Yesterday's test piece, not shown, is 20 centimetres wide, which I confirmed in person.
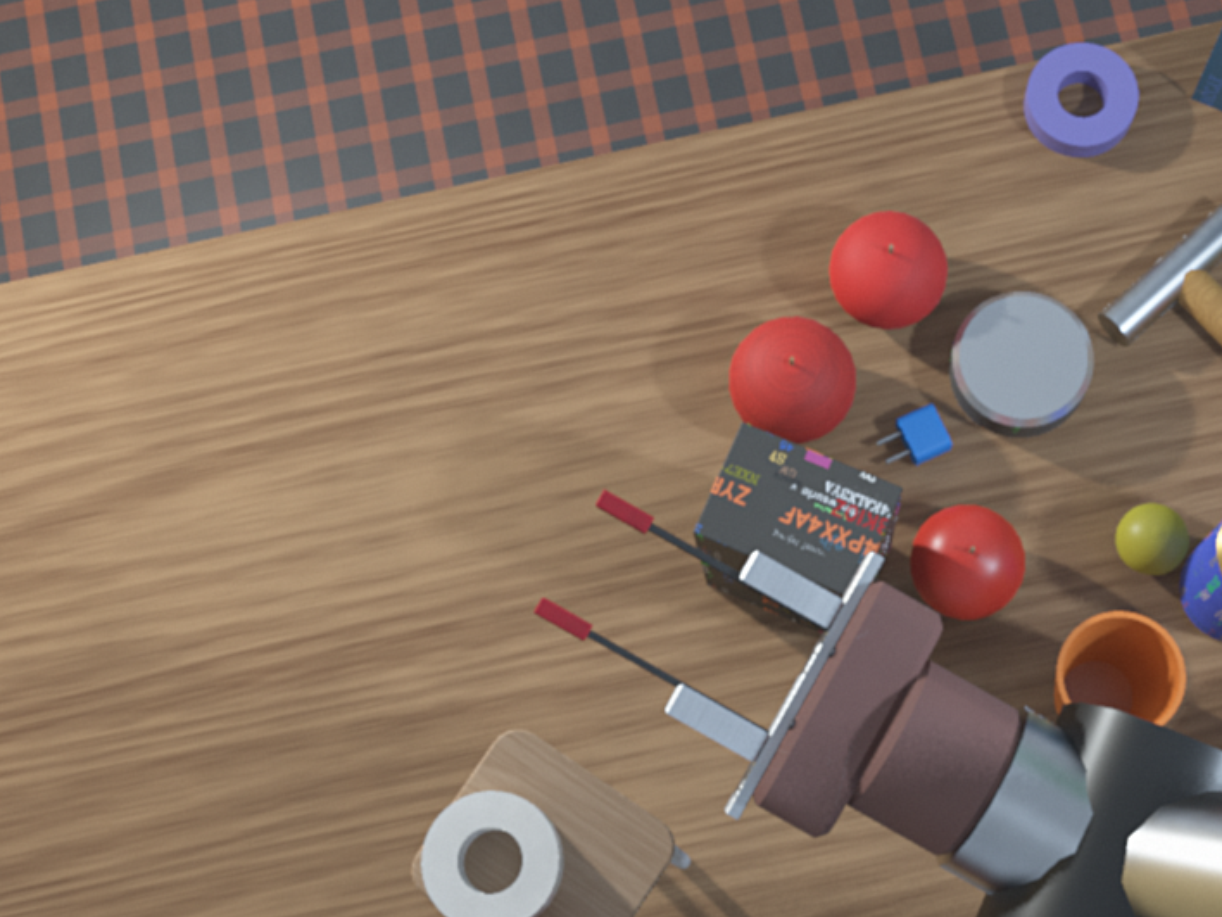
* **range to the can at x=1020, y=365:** 122 centimetres.
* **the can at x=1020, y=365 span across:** 8 centimetres.
